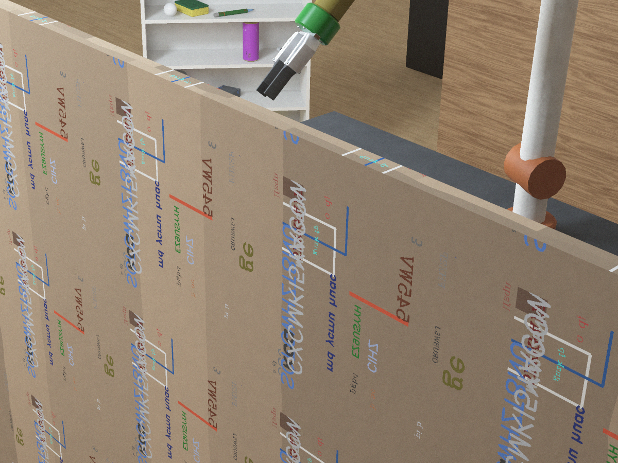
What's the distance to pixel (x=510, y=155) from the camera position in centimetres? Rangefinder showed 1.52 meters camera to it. Seen from the camera, pixel (x=510, y=155) lies at a depth of 152 cm.
